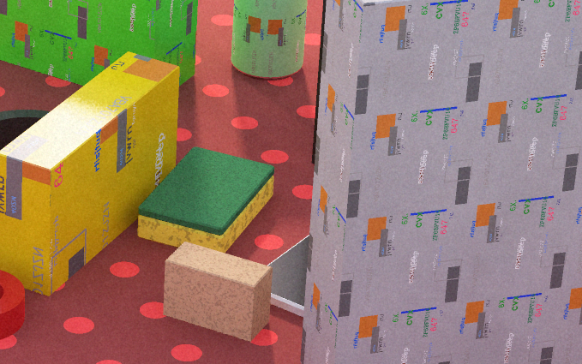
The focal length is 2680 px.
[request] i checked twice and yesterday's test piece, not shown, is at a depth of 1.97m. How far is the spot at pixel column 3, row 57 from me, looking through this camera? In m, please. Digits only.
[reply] 1.96
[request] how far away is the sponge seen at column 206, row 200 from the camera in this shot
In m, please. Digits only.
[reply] 1.75
